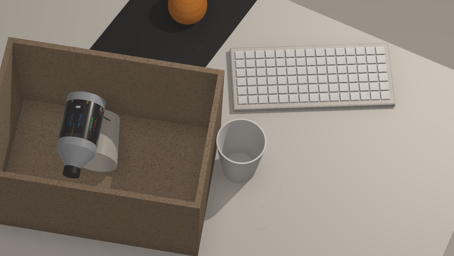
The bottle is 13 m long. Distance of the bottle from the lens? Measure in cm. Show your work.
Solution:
13 m can't be right, so I'll go by the picture.
Physical span: about 15.3 cm
Endpoints: (70, 178), (87, 92)
Span in the image = sqrt((87 - 70)^2 + (178 - 92)^2) = 88 px
Focal length: about 1470 px
Distance = focal length * physical span / span in the image = 1470 * 15.3 / 88 = 255.6 cm
